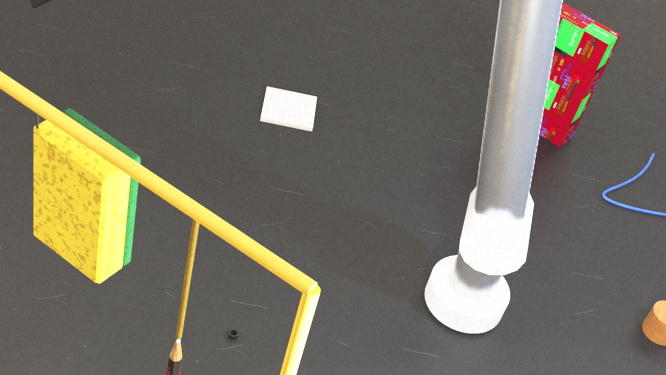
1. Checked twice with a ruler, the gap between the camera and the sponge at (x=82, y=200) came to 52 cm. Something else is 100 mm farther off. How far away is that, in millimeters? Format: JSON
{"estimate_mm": 620}
